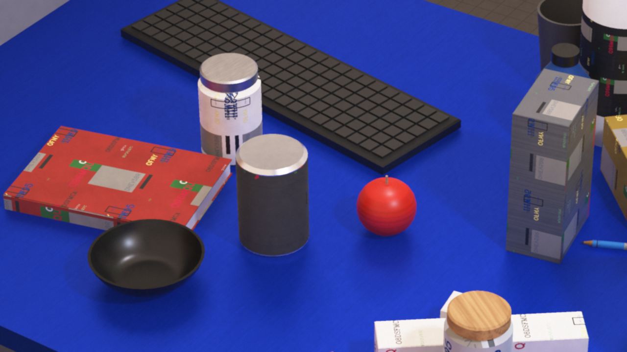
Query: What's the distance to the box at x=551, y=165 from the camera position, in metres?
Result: 2.06
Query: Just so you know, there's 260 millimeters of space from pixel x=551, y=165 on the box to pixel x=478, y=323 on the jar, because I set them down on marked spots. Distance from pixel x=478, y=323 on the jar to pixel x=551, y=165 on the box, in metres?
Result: 0.26
